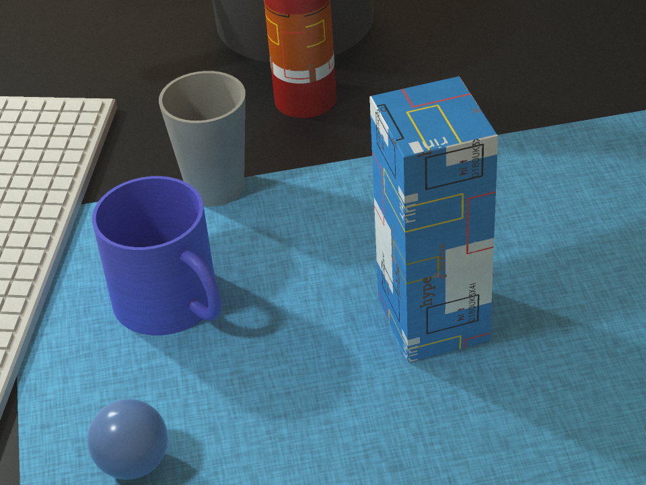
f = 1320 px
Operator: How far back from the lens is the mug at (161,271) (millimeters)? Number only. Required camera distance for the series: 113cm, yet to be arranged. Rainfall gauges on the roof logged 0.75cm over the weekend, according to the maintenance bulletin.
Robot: 1008
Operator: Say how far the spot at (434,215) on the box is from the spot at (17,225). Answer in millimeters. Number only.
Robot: 403
